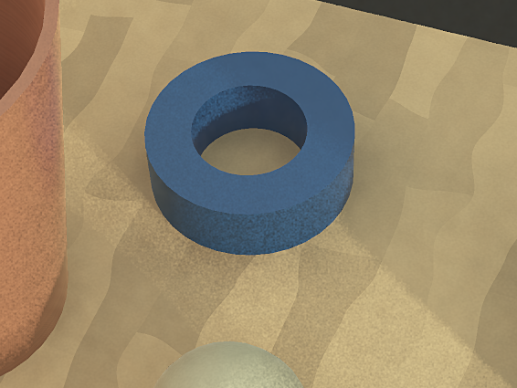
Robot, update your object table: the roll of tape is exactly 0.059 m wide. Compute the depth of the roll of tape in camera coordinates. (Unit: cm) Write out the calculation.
Physical size ≈ 5.9 cm (your figure)
Edges: (146, 149), (354, 156)
Apparent size = √((354 - 146)² + (156 - 149)²) = 208 px
Focal length ≈ 1390 px
Depth = focal length × physical size / apparent size = 1390 × 5.9 / 208 = 39.4 cm
